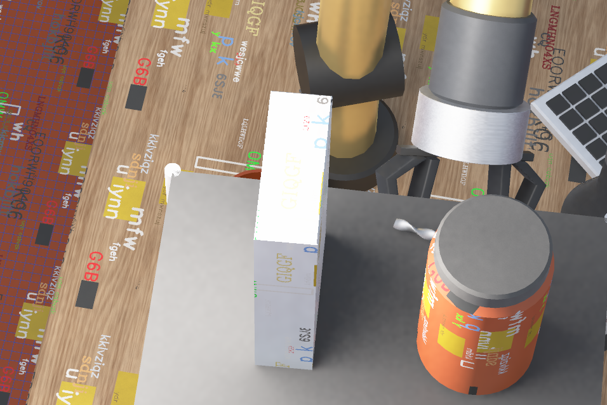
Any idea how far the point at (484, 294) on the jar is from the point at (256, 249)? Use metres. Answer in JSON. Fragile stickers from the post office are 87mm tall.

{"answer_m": 0.13}

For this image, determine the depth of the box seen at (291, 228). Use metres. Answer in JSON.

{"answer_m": 1.27}

